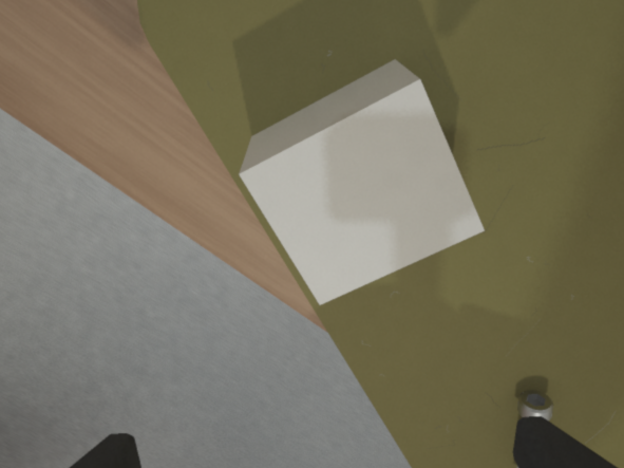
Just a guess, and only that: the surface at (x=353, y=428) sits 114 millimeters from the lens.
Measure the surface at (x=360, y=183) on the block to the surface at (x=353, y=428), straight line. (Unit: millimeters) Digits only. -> 1172
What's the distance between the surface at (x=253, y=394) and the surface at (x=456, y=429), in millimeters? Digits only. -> 999
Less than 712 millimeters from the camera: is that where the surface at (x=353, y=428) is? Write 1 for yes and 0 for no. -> 0
